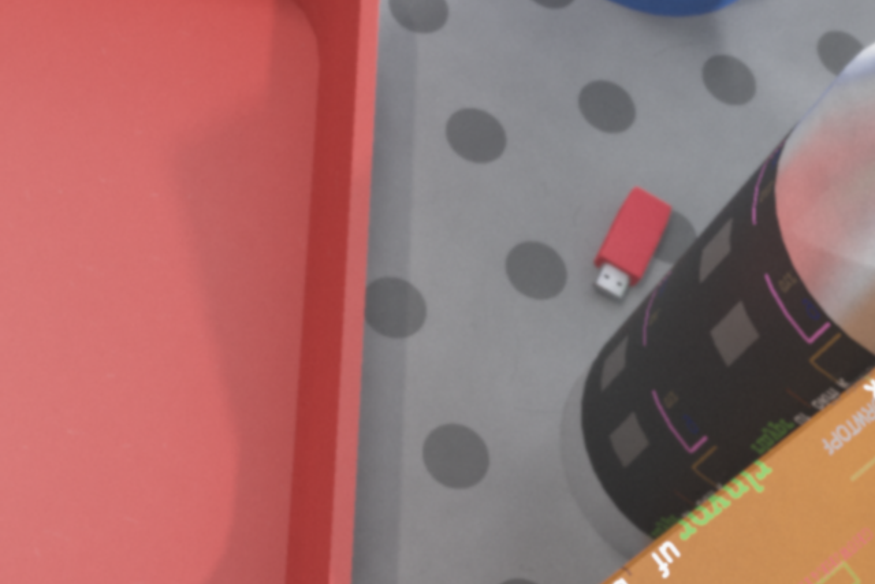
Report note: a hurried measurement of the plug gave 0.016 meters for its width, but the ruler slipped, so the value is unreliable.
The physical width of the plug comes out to 0.012 meters.
